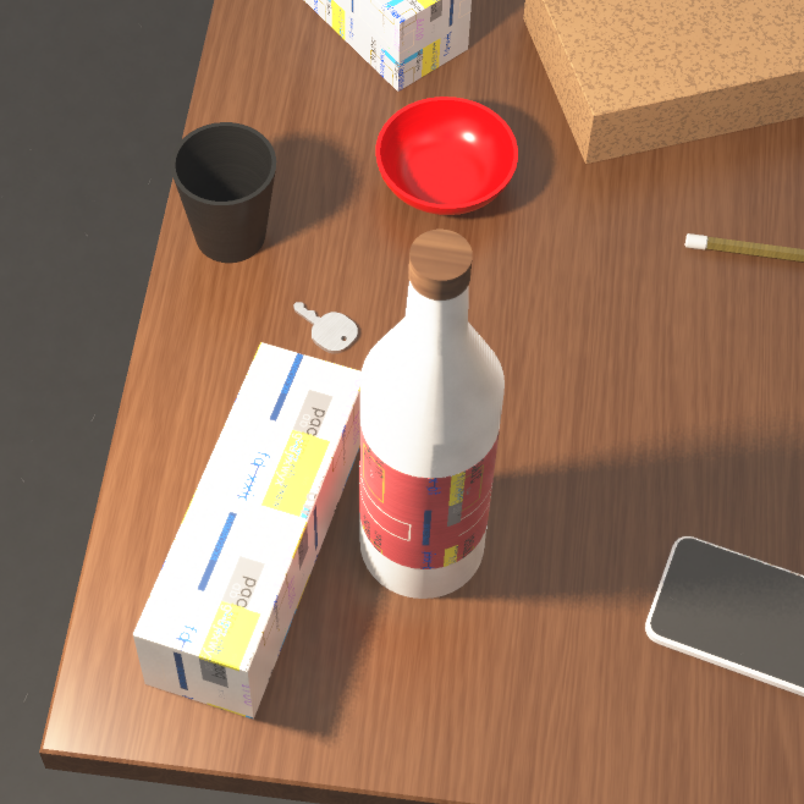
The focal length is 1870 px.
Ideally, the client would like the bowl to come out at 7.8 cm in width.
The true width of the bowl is 9.6 cm.
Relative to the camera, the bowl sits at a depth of 129.9 cm.
